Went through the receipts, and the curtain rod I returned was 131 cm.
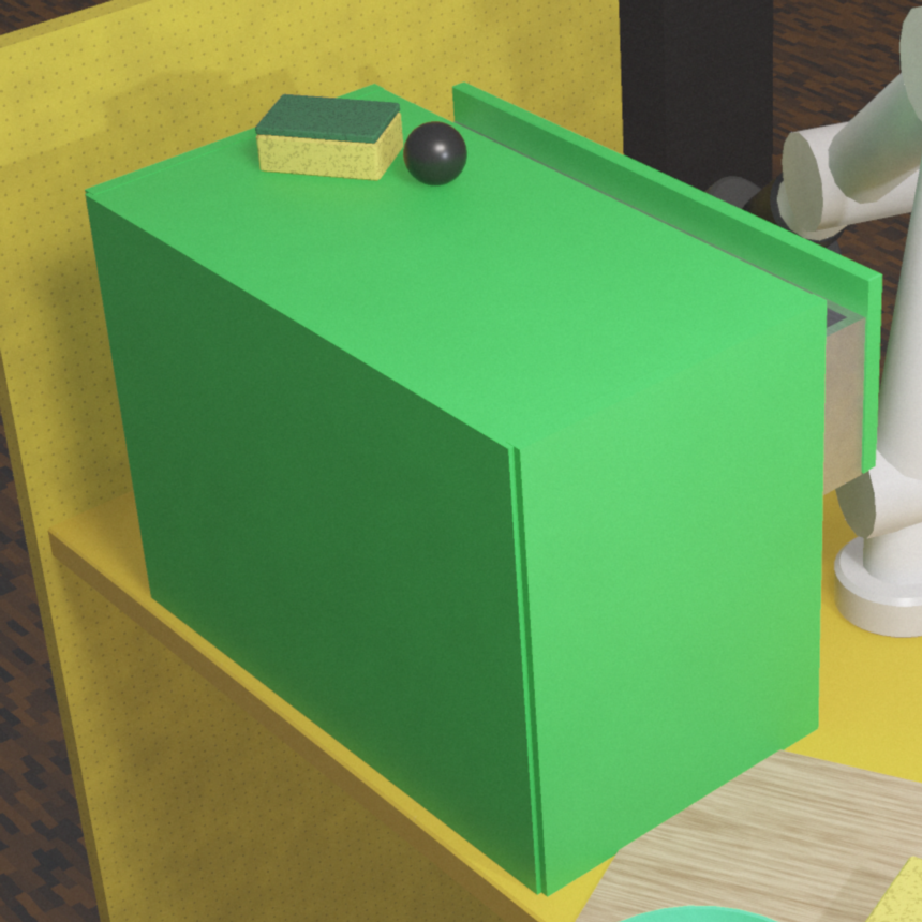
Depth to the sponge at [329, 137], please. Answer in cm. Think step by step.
True span ≈ 10.0 cm
Edge pixels: (255, 131), (402, 143)
Span in the image = √((402 - 255)² + (143 - 131)²) = 147 px
Focal length ≈ 2470 px
Depth = focal length · true span / span in the image = 2470 · 10.0 / 147 = 168.0 cm
